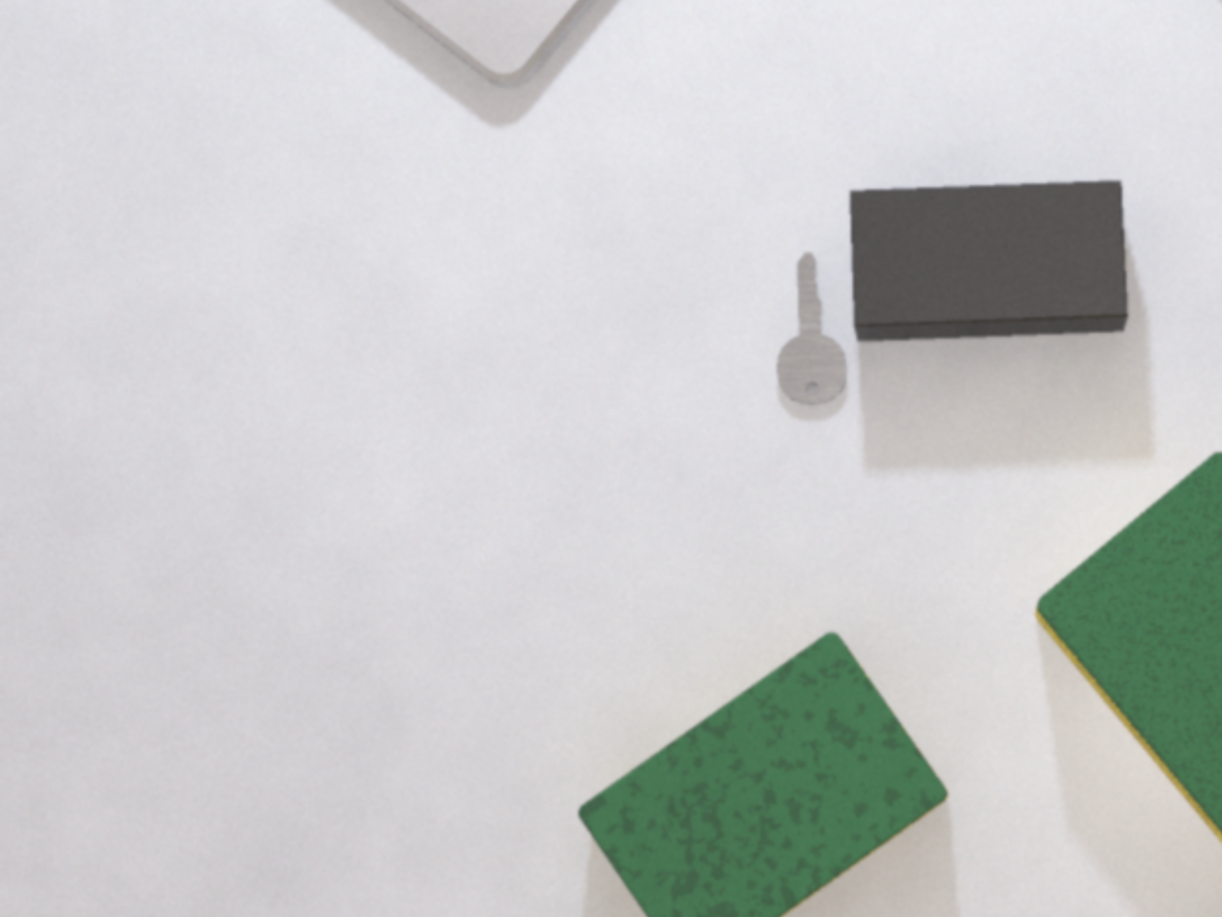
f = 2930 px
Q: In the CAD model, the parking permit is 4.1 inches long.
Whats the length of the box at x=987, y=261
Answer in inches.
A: 3.1 inches.
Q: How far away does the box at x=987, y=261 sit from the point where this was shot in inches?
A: 33.1 inches.
